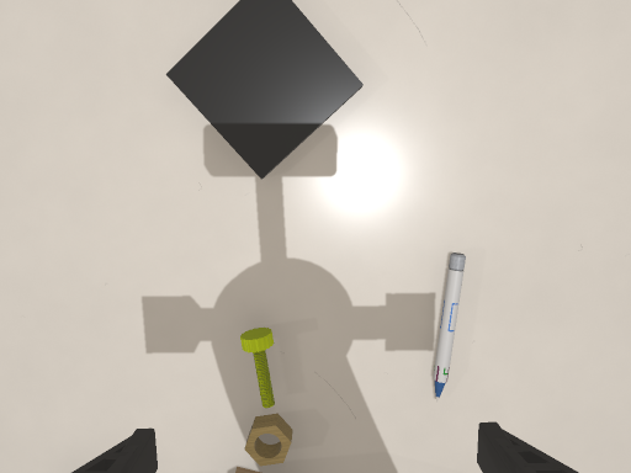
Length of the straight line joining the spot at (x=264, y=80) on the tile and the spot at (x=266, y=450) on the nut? 225 mm
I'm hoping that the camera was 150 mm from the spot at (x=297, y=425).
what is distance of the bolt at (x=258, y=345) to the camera 255 mm
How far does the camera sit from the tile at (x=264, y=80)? 241 mm
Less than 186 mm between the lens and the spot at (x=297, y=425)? No
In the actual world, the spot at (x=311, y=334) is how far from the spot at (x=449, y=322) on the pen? 84 mm
